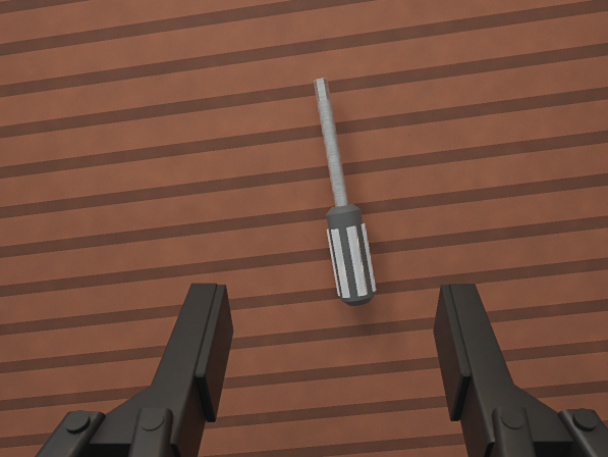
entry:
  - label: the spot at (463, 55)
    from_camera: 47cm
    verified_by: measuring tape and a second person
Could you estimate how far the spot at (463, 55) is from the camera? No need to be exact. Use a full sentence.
Measured from the camera, the spot at (463, 55) is 47cm away.
